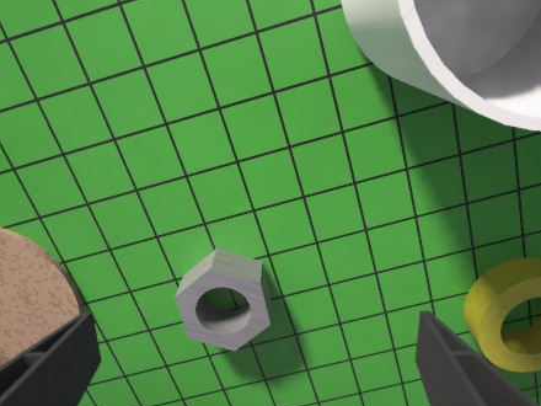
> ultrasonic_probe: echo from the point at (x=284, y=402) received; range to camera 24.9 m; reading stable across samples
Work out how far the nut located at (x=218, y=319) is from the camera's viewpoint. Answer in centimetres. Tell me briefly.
About 22.1 centimeters from the camera.
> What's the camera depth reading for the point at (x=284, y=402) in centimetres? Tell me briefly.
Roughly 24.9 centimeters. The 24.9 m figure must have the wrong number or unit.
